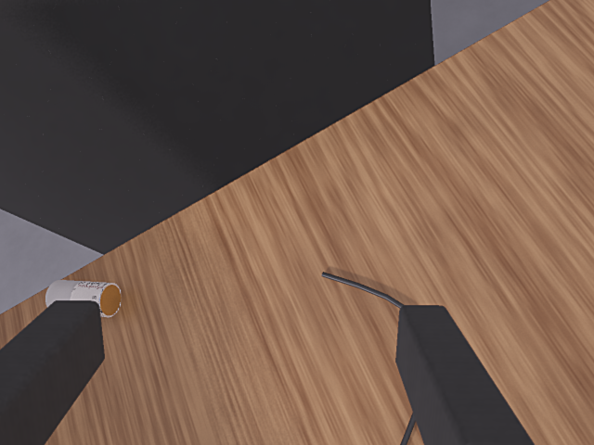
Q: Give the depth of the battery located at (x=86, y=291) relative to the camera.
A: 37 centimetres
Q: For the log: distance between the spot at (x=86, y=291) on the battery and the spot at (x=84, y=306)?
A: 29.1 centimetres
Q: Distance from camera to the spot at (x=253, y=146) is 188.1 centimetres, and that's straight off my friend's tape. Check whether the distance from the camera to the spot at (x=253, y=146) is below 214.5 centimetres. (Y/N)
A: Y
